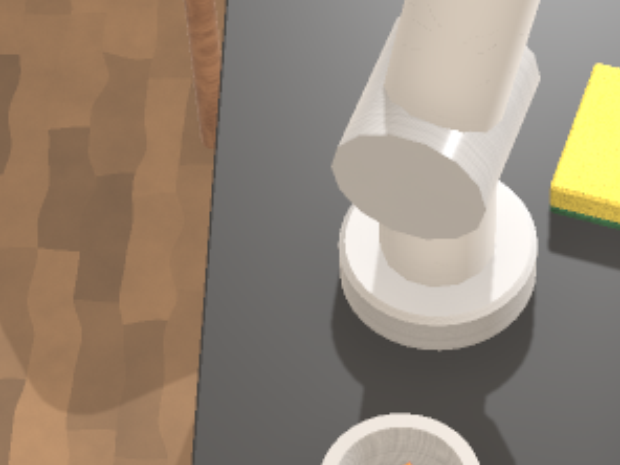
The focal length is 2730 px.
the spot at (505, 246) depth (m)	1.67
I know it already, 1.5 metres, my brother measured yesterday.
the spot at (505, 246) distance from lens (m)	1.5
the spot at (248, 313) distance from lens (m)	1.52
